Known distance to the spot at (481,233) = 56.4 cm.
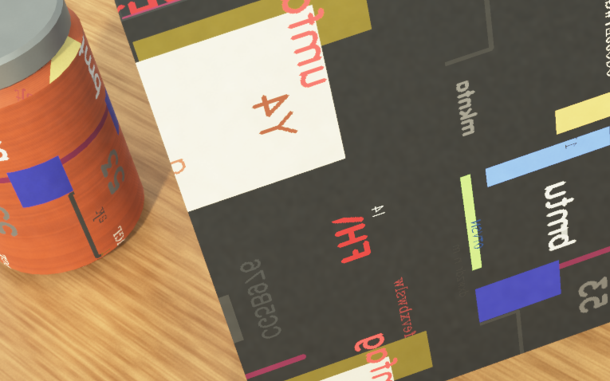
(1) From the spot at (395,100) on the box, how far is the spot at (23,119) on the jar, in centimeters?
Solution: about 23.3 cm
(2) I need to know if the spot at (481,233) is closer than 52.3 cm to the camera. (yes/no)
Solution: no
